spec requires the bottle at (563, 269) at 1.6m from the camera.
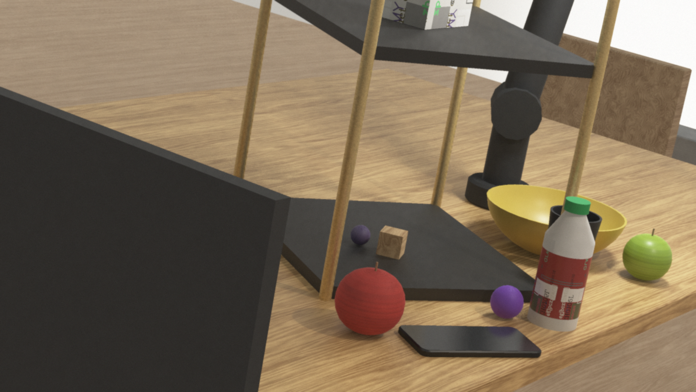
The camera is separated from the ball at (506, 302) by 1.92m.
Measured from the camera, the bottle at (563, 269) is 1.91m away.
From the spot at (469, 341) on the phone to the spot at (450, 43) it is 0.36m.
